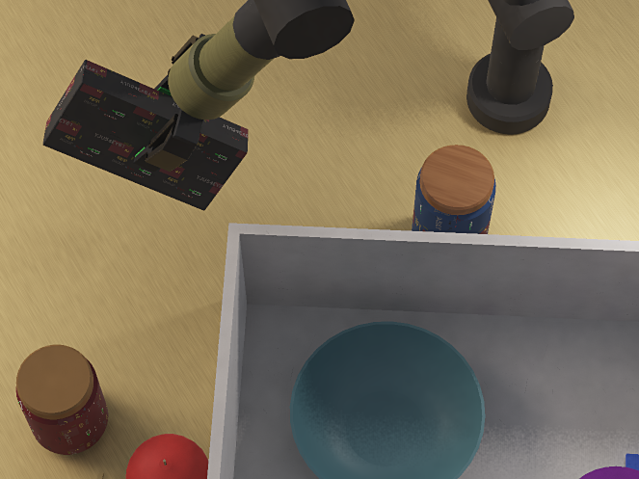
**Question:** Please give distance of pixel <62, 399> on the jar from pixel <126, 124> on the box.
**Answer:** 0.9 ft.

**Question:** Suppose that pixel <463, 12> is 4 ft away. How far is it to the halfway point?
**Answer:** 2 ft.

